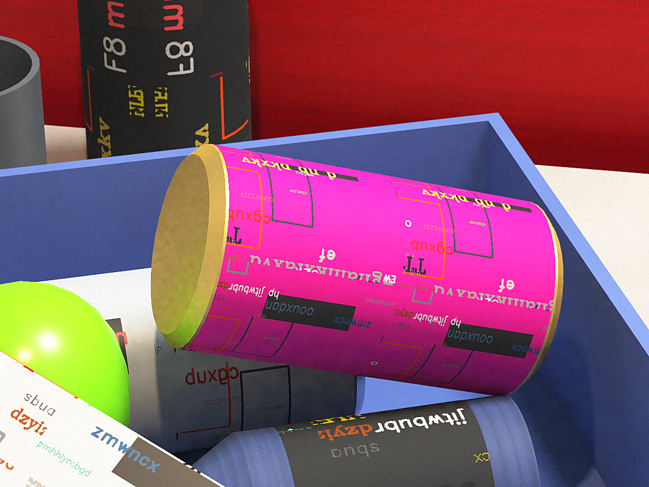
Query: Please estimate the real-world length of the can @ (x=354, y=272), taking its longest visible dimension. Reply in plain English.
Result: It's 134 millimeters long.
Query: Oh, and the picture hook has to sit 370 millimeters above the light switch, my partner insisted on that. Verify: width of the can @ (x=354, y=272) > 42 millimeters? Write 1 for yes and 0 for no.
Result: 1
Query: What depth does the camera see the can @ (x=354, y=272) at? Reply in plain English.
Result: The depth is 695 millimeters.
